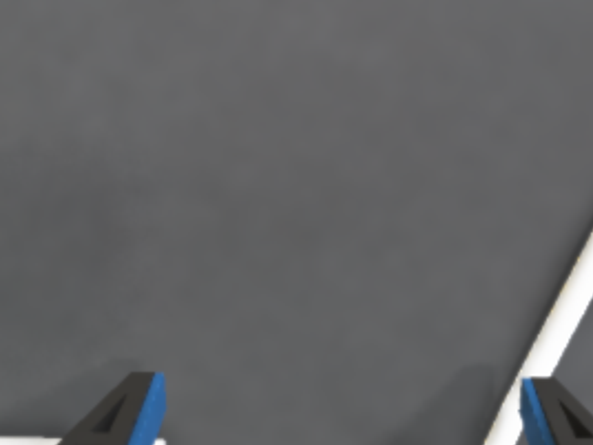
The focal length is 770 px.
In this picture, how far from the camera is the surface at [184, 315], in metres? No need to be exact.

0.17

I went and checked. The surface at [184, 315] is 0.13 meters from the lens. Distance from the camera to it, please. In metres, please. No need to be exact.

0.13

